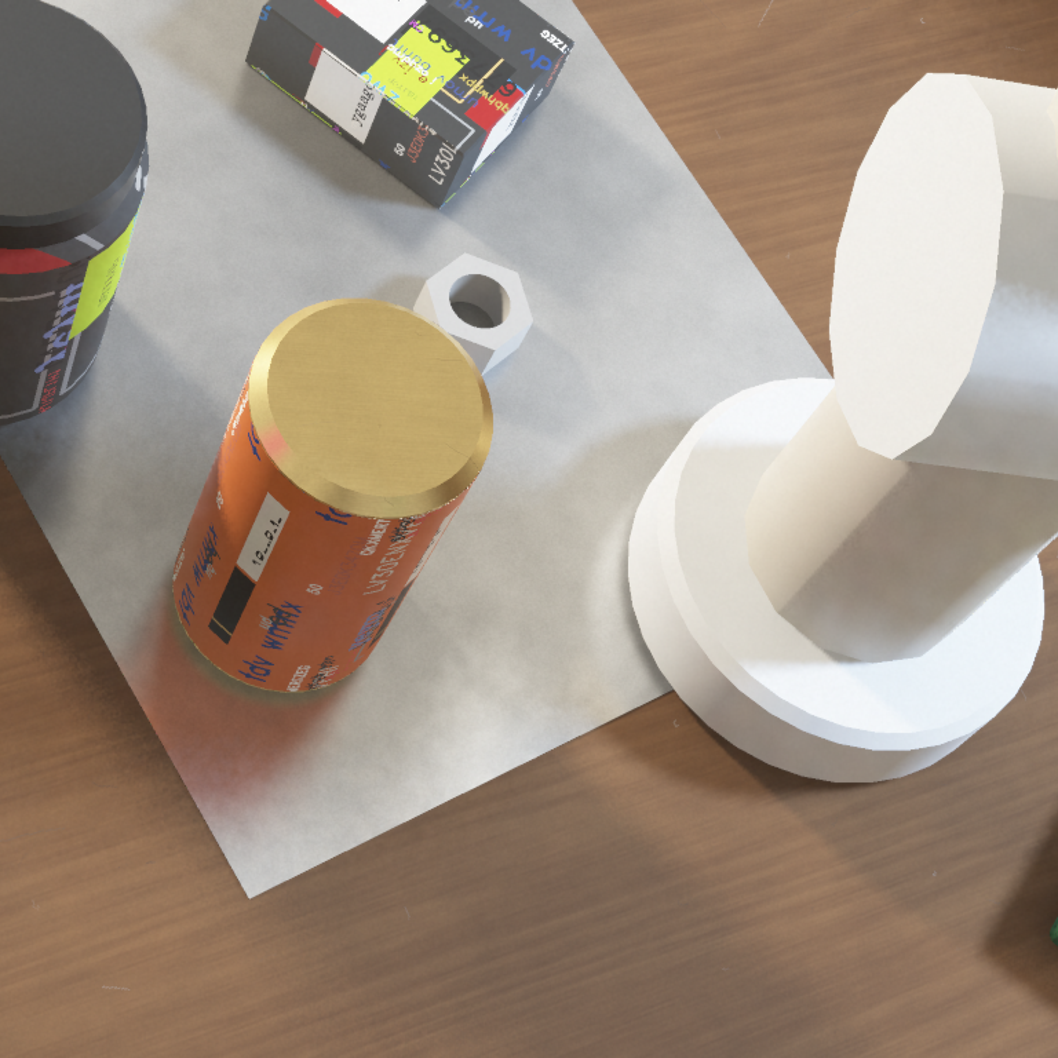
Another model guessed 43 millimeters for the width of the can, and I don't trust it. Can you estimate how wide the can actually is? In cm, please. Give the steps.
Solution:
Depth ≈ 65.6 cm
Opposite edges: (221, 443), (433, 549)
Size in pixels = √((433 - 221)² + (549 - 443)²) = 237 px
Focal length ≈ 2450 px
Physical size = depth · size in pixels / focal length = 65.6 · 237 / 2450 = 6.3 cm
